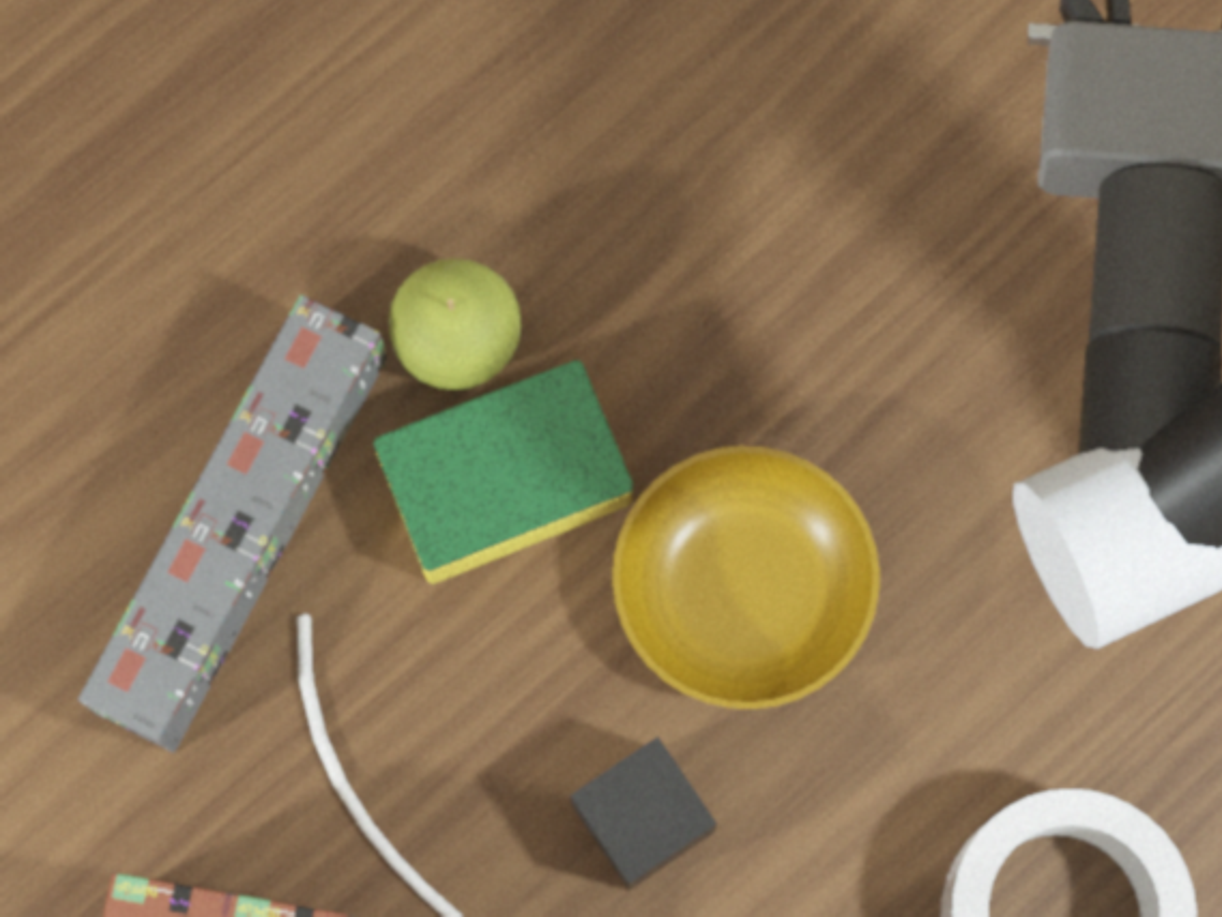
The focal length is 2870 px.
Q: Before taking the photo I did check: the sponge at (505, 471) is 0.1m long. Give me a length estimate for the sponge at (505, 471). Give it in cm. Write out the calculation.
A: Actual size = 10.0 cm (from the question)
Answer: 10.0 cm
